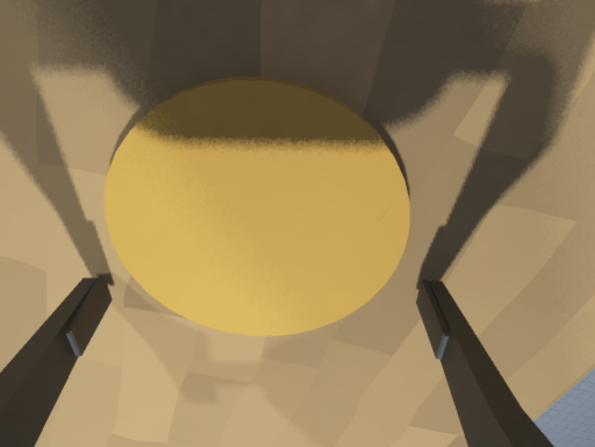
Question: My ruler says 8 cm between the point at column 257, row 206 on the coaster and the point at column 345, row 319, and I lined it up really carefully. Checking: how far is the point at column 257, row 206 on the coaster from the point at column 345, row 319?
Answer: 8 cm

